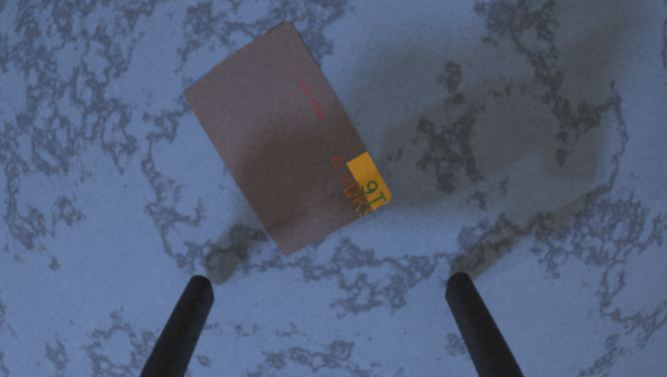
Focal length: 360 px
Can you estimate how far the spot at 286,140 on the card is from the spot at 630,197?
178 mm
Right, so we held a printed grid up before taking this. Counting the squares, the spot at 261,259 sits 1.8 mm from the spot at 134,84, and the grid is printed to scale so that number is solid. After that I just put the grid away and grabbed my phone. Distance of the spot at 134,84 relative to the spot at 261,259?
I think there's been a mix-up: it looks like 99 mm, not 1.8 mm.
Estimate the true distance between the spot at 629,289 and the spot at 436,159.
154 mm
